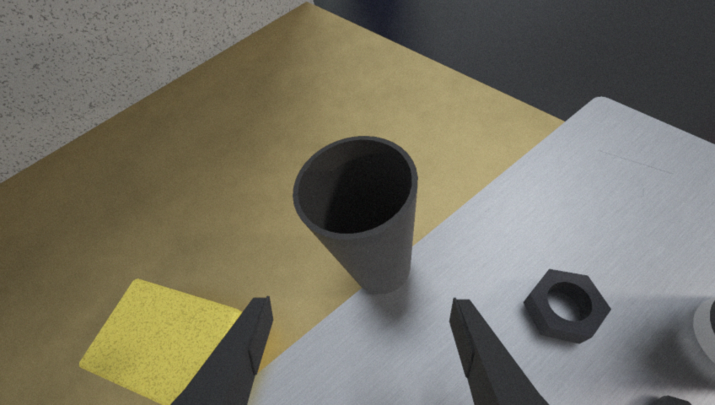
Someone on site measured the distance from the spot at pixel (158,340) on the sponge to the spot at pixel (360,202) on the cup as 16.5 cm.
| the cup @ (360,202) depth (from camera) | 23.1 cm |
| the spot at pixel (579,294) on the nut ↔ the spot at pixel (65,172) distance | 55 cm |
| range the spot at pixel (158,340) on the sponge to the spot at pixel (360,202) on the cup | 16.5 cm |
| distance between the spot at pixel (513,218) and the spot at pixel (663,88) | 139.6 cm |
